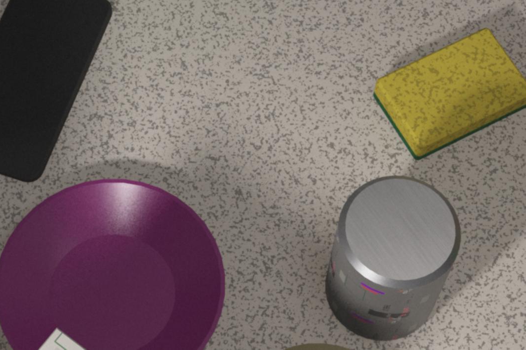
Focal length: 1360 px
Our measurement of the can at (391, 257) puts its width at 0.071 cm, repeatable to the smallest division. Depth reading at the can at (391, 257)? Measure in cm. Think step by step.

0.071 cm can't be right, so I'll go by the picture.
Real span ≈ 7.1 cm
Endpoints: (335, 236), (445, 280)
Span in the image = √((445 − 335)² + (280 − 236)²) = 118 px
Distance = focal length × real span ÷ span in the image = 1360 × 7.1 ÷ 118 = 81.8 cm
